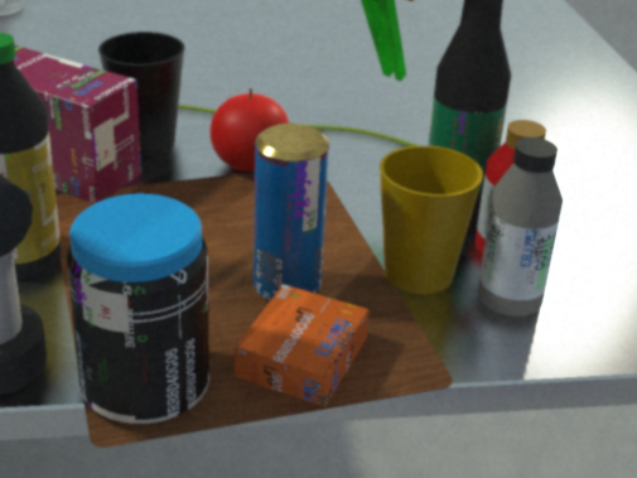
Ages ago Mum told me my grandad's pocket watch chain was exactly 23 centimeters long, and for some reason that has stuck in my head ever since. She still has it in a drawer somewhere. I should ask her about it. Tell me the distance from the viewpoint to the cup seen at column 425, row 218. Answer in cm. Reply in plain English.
Close to 75.2 centimeters.

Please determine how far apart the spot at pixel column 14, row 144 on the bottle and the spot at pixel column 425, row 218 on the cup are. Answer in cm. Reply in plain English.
Around 30.8 centimeters, point to point.

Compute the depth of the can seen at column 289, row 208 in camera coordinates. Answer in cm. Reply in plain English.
Roughly 72.7 centimeters from the viewpoint.

